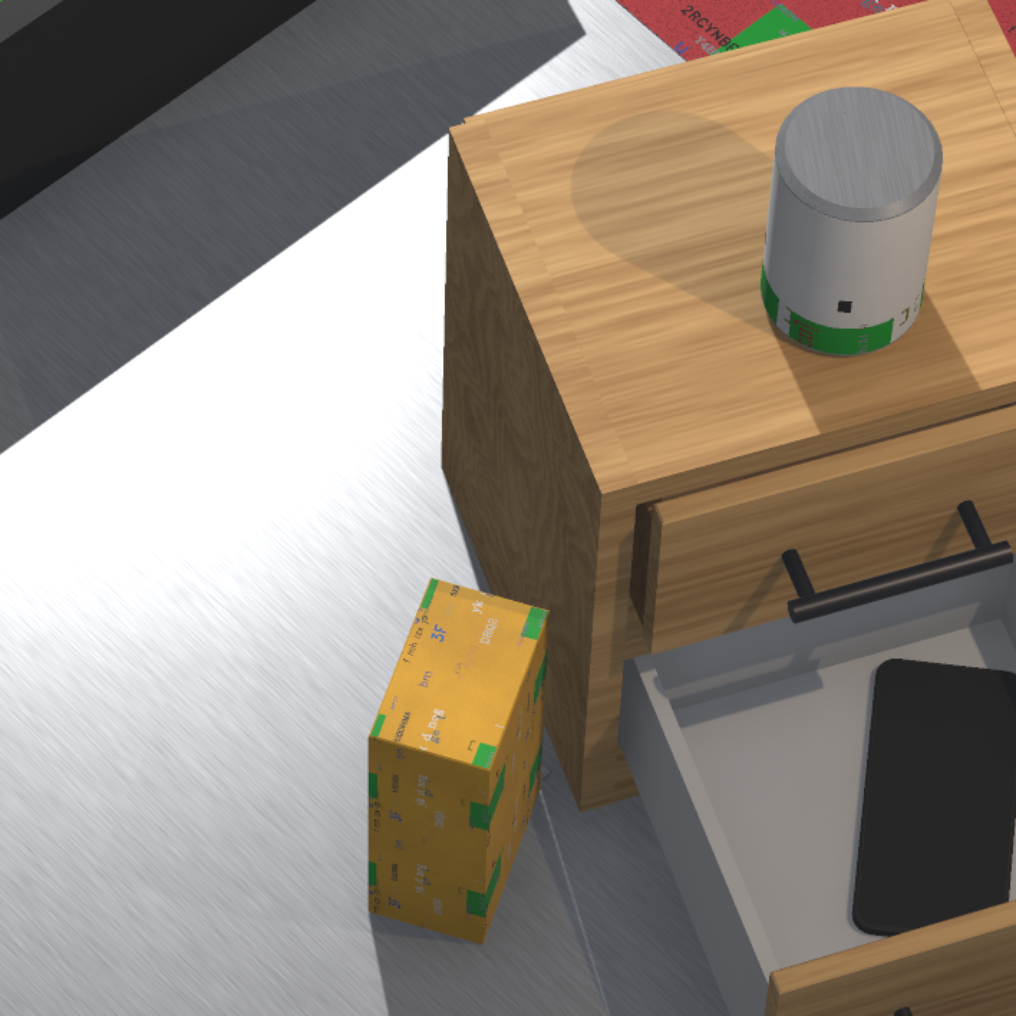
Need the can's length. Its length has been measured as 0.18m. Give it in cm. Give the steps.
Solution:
Physical span ≈ 18.0 cm, as given
There's nothing to calculate: the length is 18.0 cm.
